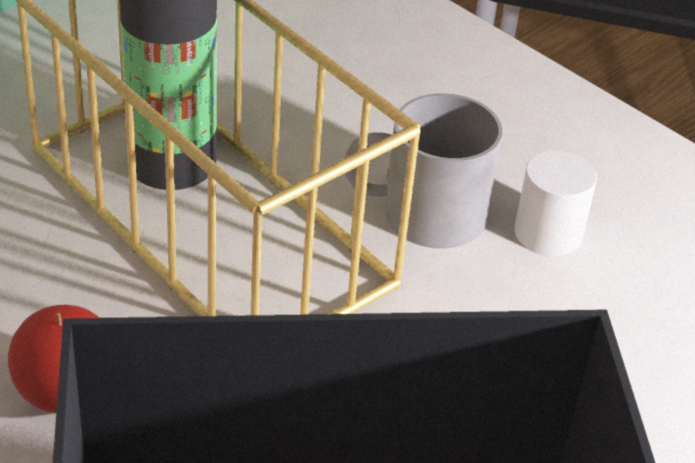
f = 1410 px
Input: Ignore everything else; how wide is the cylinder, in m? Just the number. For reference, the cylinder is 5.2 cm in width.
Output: 0.052
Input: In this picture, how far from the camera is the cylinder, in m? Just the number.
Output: 1.091
